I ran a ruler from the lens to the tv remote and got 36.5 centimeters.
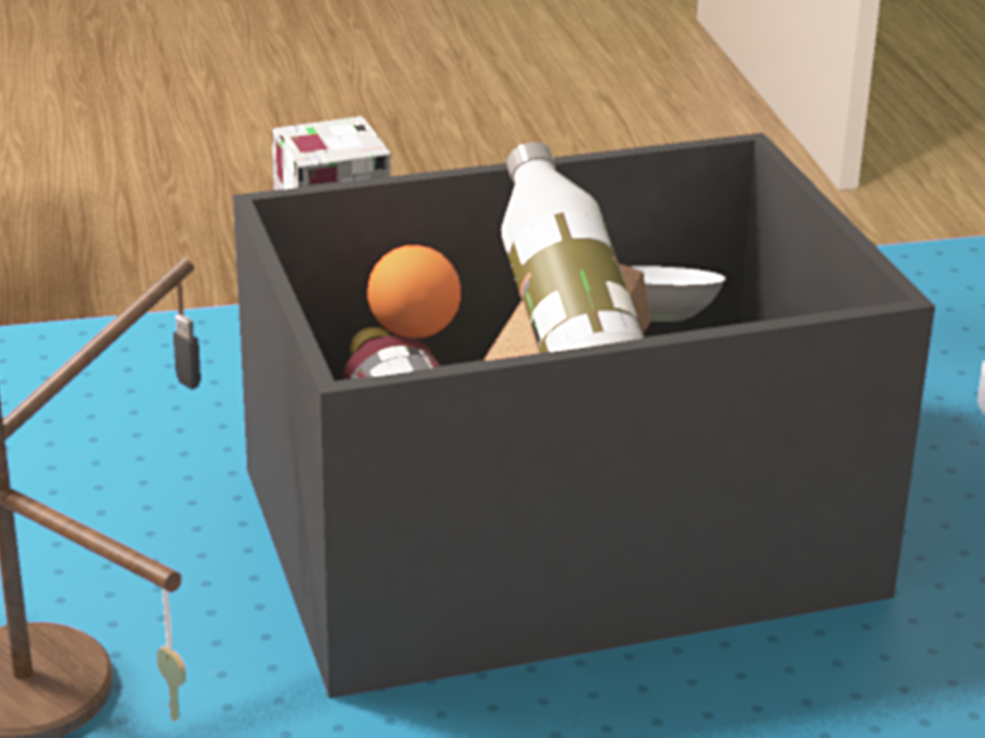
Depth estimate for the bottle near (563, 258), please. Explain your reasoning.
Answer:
Real span: about 6.2 cm
Opposite edges: (512, 265), (606, 233)
Span in pixels = sqrt((606 - 512)^2 + (265 - 233)^2) = 99 px
Focal length: about 2080 px
Distance = focal length * real span / span in pixels = 2080 * 6.2 / 99 = 130.3 cm
